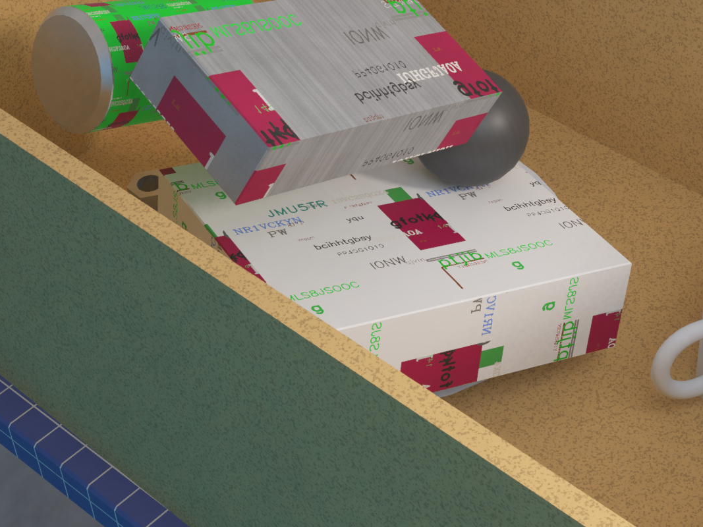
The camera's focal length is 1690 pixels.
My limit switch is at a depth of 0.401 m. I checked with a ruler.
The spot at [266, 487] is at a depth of 0.796 m.
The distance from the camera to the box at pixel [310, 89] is 0.808 m.
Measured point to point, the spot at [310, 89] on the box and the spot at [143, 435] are 0.204 m apart.
